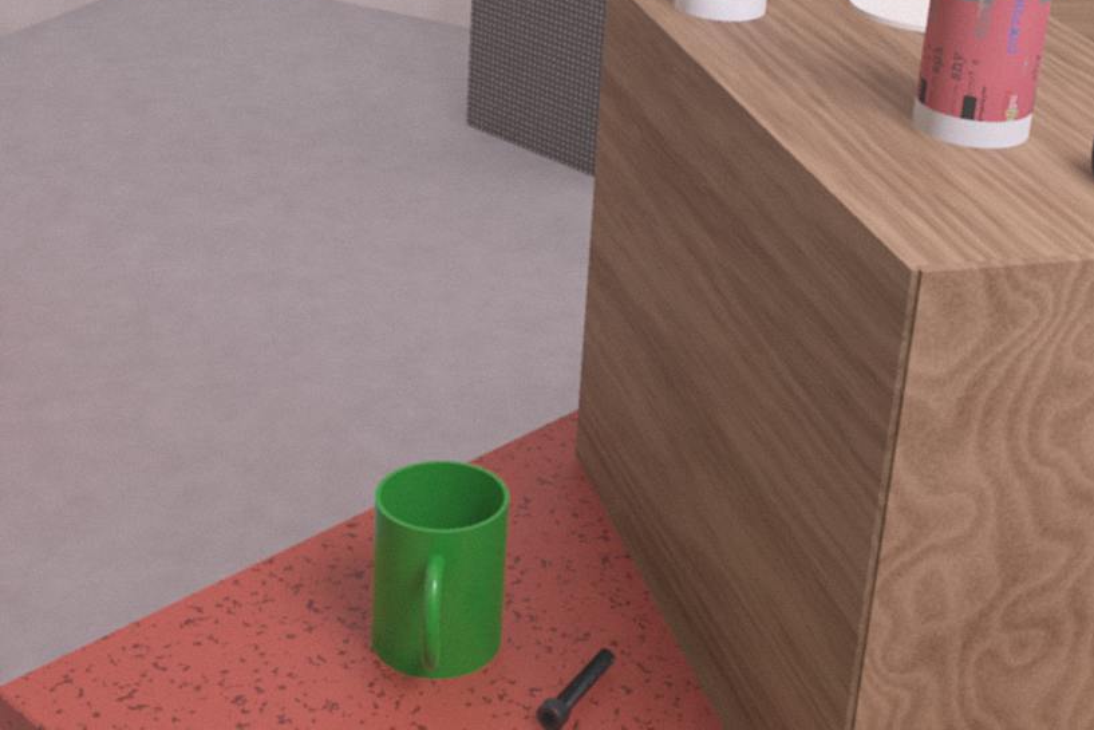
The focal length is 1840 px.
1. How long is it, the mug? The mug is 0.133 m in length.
0.133 m
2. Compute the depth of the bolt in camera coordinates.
roughly 1.107 m
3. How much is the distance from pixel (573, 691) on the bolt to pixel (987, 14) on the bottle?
roughly 0.476 m
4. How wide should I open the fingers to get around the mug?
roughly 0.079 m
